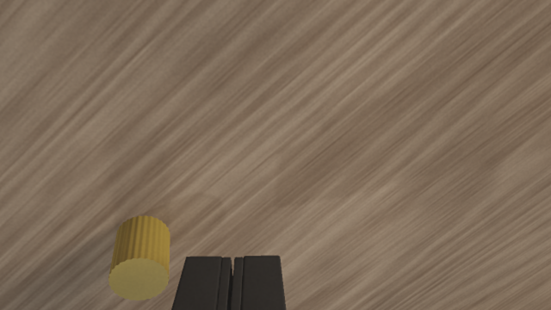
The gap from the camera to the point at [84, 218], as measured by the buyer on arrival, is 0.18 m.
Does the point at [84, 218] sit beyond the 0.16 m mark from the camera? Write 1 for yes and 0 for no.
1
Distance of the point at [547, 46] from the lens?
The depth is 0.18 m.
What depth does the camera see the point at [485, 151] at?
0.202 m.
